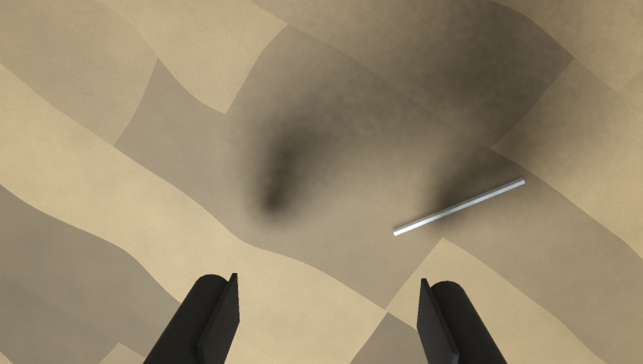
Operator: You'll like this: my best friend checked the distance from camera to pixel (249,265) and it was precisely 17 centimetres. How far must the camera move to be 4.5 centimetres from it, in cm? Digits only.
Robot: 12.5
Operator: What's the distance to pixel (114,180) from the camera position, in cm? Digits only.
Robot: 16.2
